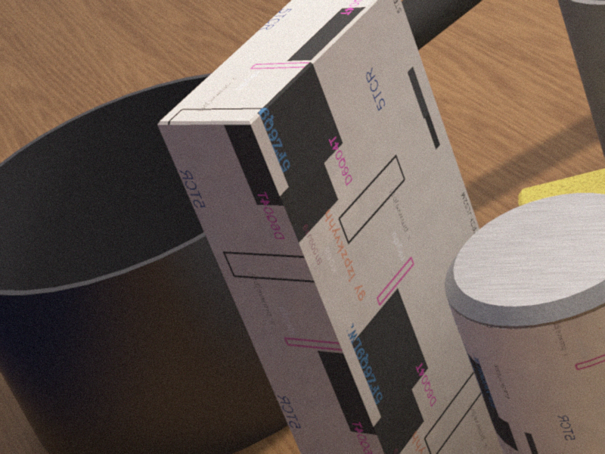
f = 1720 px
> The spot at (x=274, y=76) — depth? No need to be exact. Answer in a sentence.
I'd estimate 52 cm.
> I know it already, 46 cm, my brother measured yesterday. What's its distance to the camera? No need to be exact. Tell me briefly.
46 cm.
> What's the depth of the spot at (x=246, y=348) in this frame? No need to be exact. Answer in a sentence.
That's 59 cm.
